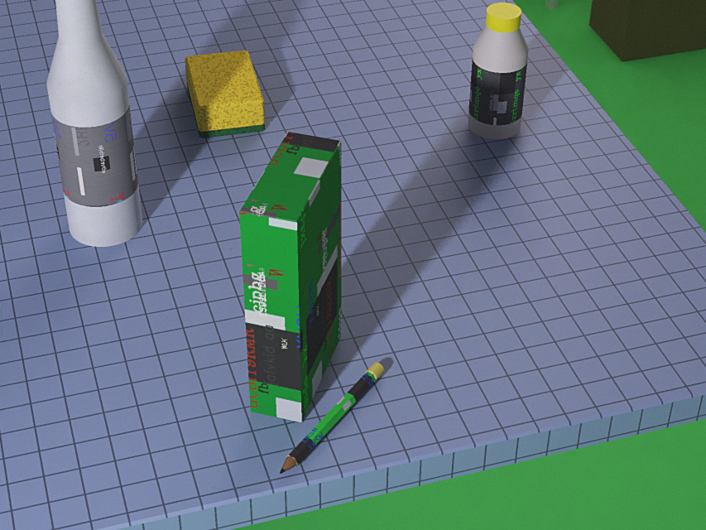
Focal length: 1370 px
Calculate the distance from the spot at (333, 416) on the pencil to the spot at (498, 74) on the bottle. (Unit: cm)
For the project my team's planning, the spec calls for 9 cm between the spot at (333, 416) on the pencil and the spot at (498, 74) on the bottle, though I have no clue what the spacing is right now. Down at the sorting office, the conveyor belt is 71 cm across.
39.1 centimeters
